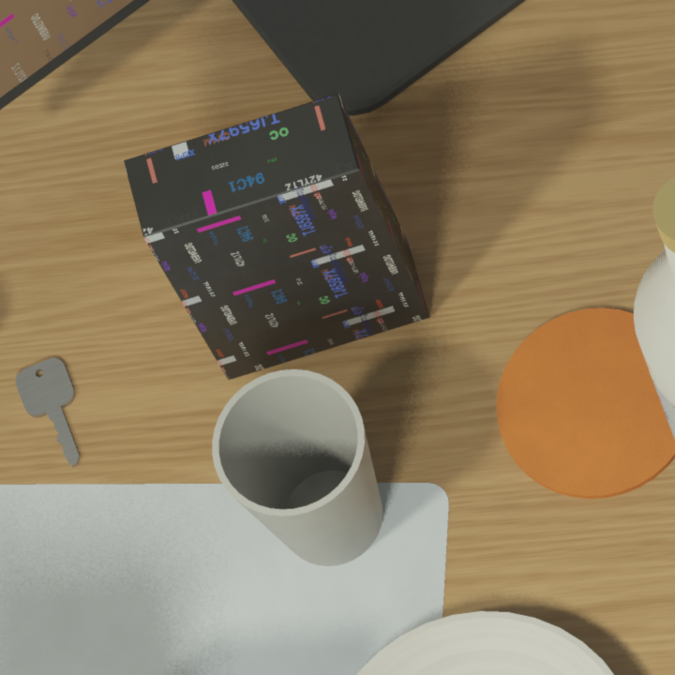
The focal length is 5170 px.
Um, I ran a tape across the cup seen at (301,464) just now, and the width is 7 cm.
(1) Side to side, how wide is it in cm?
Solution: 7 cm
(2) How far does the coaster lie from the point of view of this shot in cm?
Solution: 248 cm
